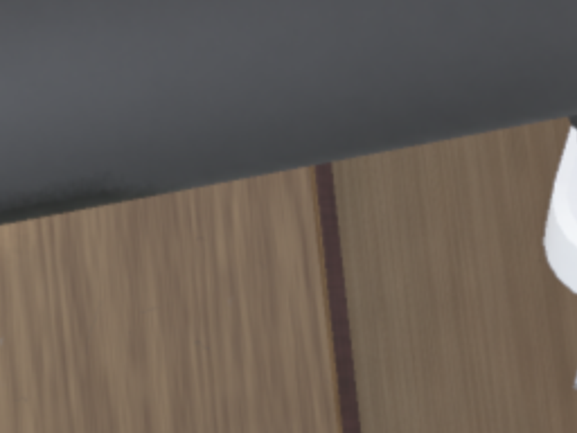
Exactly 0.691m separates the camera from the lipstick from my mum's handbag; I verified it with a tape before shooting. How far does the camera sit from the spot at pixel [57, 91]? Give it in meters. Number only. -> 0.73
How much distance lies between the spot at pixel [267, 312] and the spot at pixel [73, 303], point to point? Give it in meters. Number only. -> 0.065
